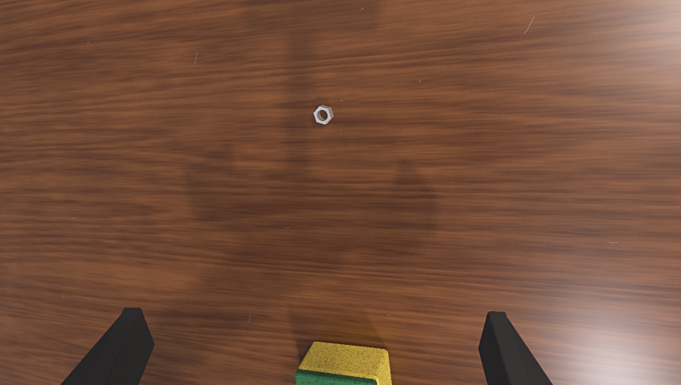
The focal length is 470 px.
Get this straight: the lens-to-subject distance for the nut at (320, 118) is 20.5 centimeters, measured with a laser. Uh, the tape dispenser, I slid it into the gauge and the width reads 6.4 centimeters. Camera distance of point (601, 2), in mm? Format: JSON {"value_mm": 158}
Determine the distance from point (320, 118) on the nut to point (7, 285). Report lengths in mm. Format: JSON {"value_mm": 279}
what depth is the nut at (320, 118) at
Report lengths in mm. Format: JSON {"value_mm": 205}
